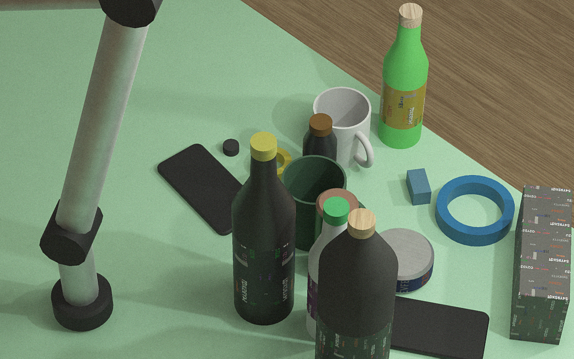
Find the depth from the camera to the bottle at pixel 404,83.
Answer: I'd say 2.03 m.
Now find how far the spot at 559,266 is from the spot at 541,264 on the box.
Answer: About 0.02 m.
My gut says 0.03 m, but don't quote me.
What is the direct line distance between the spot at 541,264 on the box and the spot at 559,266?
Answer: I get 0.02 m.
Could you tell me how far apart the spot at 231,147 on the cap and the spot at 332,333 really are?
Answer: It's about 0.44 m.
